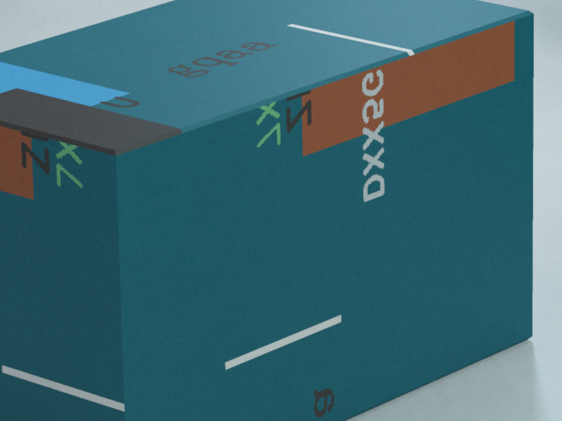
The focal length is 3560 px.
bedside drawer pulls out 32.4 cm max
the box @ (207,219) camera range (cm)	71.9
